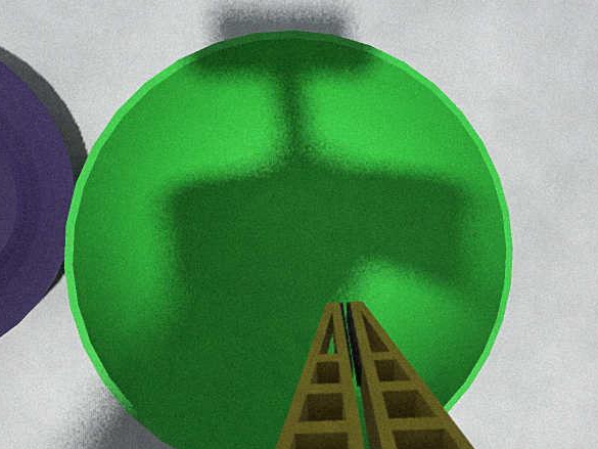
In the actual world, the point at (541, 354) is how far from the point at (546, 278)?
4.7 cm

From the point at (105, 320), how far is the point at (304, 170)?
12.3 cm

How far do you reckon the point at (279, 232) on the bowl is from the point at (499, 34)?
18 cm

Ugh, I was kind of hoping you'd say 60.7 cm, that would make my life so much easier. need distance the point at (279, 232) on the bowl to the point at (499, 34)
18 cm

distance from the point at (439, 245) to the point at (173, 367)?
14.2 cm

